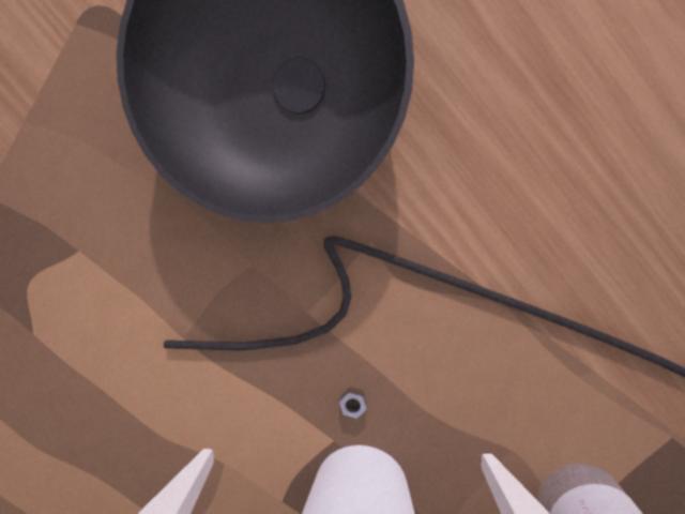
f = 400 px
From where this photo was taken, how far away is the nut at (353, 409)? Close to 21.6 cm.
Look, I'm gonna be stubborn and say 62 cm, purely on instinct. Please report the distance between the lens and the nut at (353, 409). The camera is 21.6 cm from the nut at (353, 409).
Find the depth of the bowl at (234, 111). The depth is 19.5 cm.
